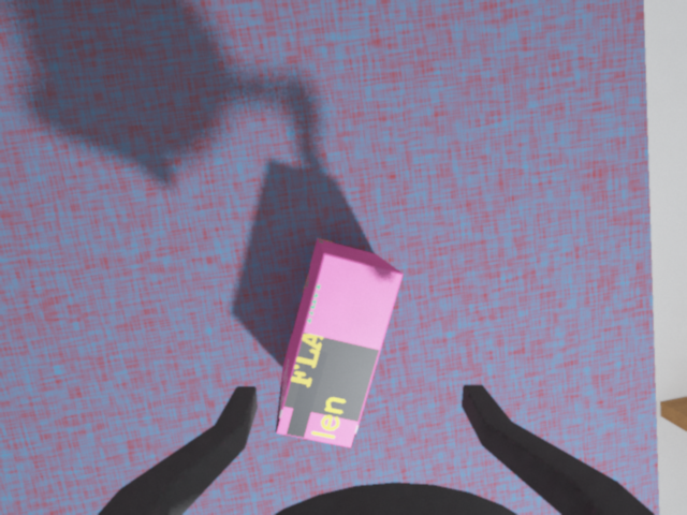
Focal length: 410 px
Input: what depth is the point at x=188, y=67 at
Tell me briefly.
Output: The camera is 26.2 cm from the point at x=188, y=67.
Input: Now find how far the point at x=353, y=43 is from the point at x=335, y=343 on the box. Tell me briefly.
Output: ~19.7 cm
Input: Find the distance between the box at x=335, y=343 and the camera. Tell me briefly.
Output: Roughly 21 cm.
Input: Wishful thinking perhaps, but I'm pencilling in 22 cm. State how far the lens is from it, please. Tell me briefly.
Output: 21 cm.
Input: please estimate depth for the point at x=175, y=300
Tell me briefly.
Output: Looks like 28.2 cm.
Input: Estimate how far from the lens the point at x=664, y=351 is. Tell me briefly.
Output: Depth: 131.6 cm.
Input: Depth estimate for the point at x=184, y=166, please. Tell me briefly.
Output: Close to 27 cm.
